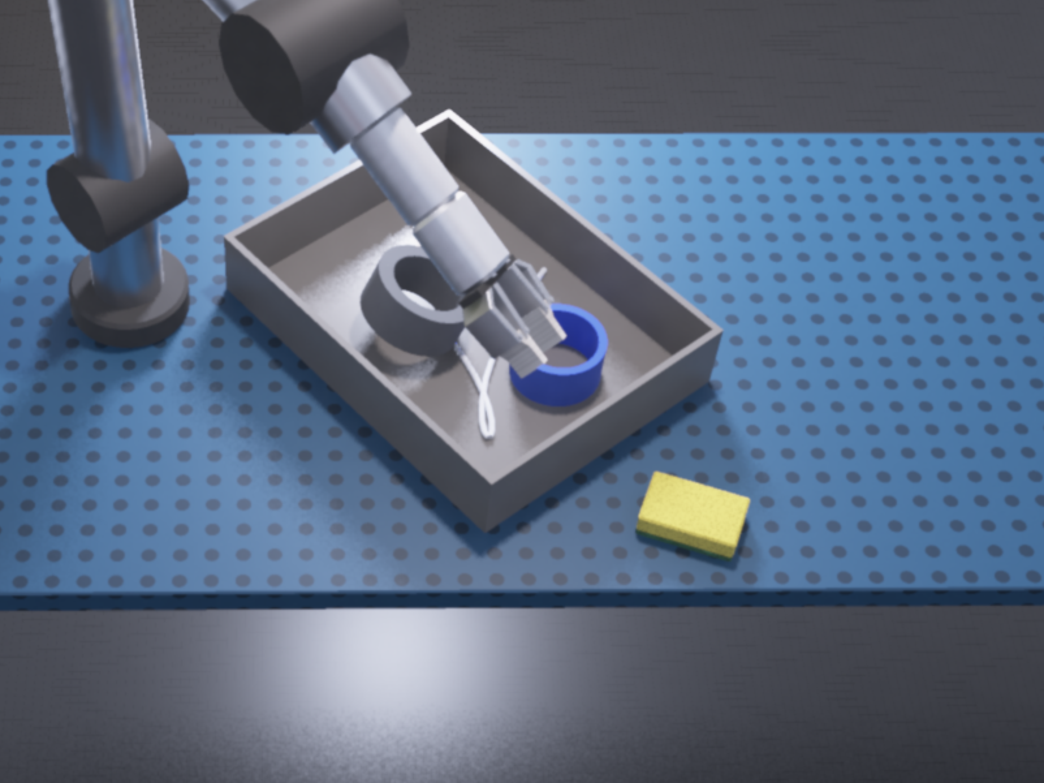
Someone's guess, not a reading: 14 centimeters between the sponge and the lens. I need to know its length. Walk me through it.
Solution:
Distance ≈ 172.5 cm
Edge pixels: (644, 502), (739, 530)
Size in pixels = √((739 − 644)² + (530 − 502)²) = 99 px
Focal length ≈ 1860 px
Real size = distance × size in pixels / focal length = 172.5 × 99 / 1860 = 9.2 cm
